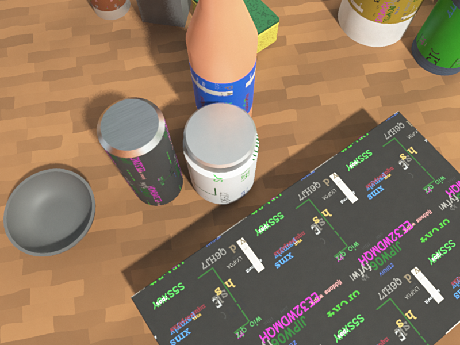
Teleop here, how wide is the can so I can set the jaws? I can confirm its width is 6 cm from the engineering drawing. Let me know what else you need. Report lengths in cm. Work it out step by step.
True span = 6.0 cm (given)
There's nothing to calculate: the width is 6.0 cm.
